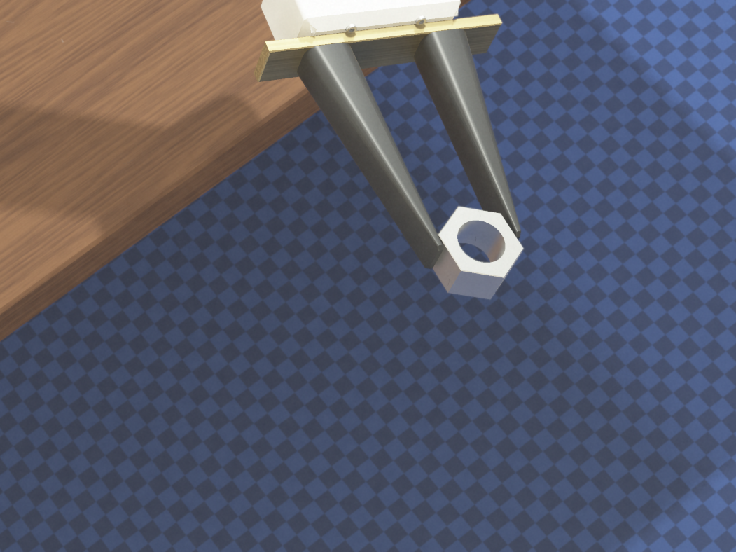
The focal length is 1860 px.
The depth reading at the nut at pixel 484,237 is 77.4 cm.
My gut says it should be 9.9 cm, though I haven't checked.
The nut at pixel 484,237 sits 77.4 cm from the camera.
